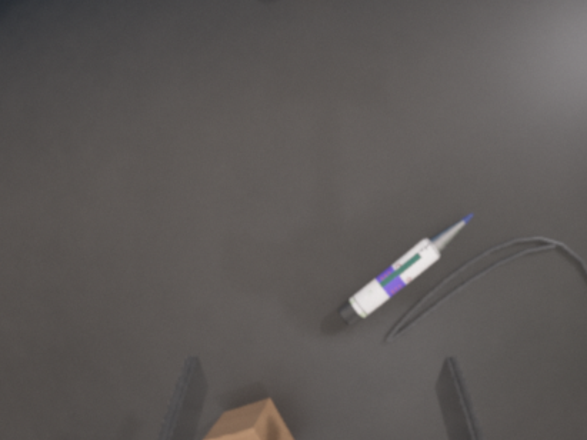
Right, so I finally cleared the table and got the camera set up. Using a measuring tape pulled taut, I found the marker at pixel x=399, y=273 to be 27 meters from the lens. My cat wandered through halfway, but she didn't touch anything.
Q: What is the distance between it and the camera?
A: 27 meters can't be right. It looks like about 0.192 meters.
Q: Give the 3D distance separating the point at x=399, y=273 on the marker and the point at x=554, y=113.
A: 0.16 meters.
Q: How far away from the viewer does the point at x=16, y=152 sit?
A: 0.284 meters.
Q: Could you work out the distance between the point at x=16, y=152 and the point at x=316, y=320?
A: 0.349 meters.
